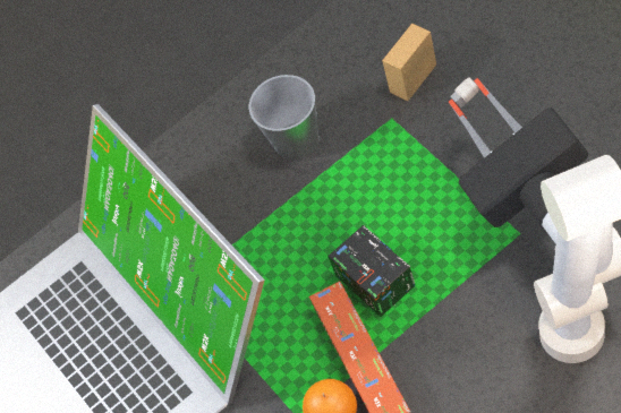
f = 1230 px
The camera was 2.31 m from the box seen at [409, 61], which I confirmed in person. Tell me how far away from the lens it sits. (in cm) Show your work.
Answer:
Distance from the camera ≈ 231.0 cm (your figure)
No estimate is needed, so the answer is 231.0 cm.
